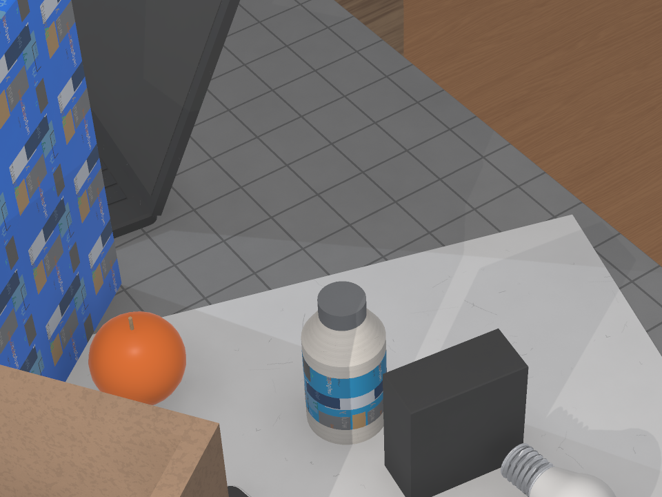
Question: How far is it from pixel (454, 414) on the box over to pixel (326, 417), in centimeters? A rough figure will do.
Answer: roughly 10 centimetres

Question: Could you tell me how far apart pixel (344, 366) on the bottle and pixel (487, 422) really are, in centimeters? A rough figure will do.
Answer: 9 centimetres or so.

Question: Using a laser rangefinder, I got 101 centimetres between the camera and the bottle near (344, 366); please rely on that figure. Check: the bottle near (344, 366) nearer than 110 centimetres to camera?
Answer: Yes.

